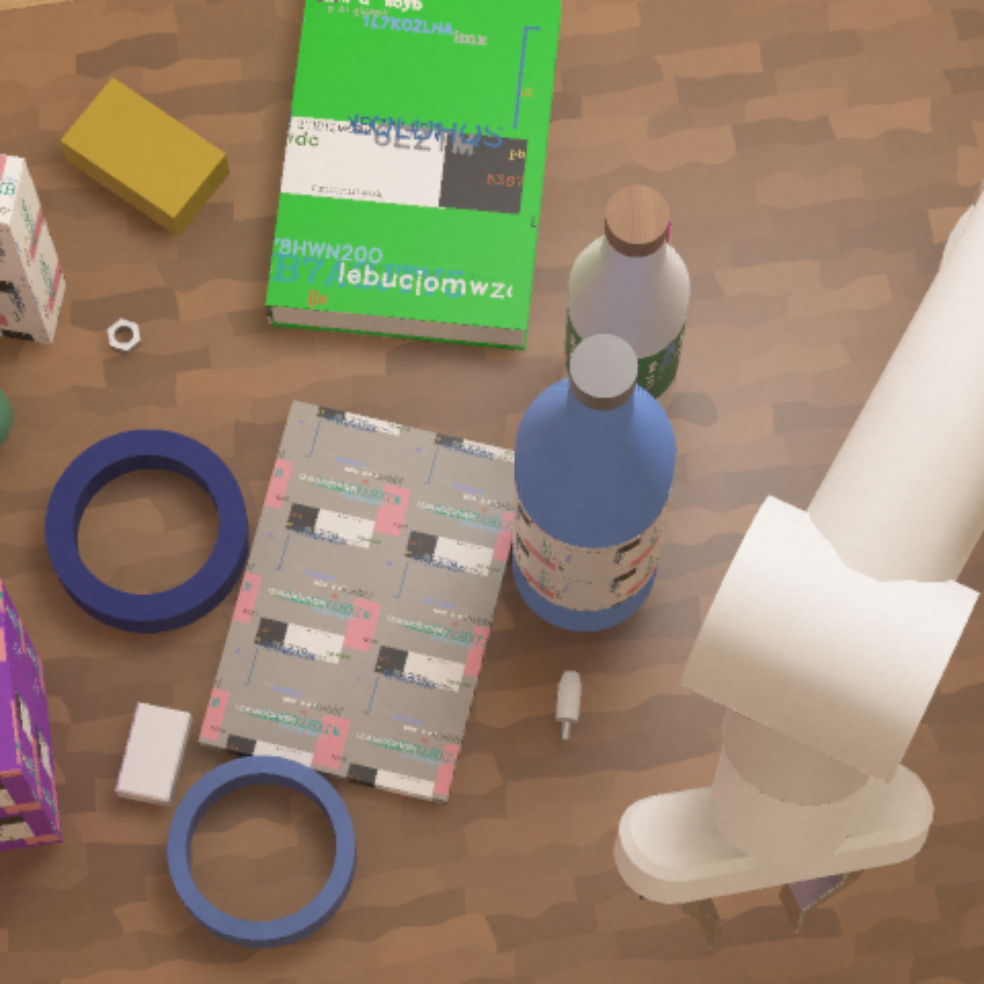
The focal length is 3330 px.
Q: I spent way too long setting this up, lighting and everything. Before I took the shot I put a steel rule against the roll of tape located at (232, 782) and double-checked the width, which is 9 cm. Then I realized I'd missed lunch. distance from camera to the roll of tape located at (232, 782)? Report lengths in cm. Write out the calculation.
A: True size ≈ 9.0 cm (your figure)
Endpoints: (169, 851), (355, 851)
Size in the image = 355 − 169 = 186 px
Distance from the camera = focal length × true size ÷ size in the image = 3330 × 9.0 ÷ 186 = 161.1 cm
